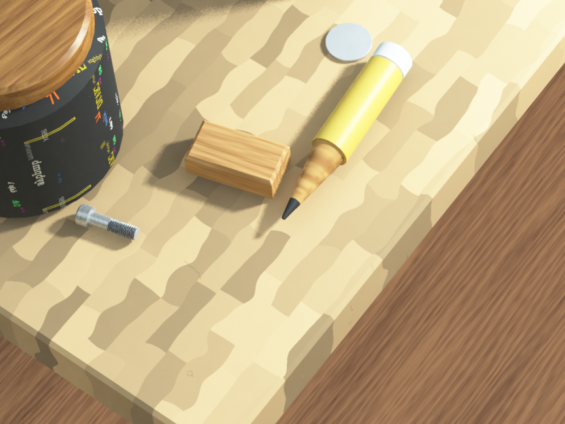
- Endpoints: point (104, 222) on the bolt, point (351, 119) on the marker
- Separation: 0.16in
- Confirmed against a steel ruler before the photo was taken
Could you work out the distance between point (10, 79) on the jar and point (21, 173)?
2.2in

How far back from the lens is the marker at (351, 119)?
33.7in

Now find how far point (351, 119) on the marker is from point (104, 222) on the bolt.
Roughly 4.5in. The 0.16in figure must have the wrong number or unit.

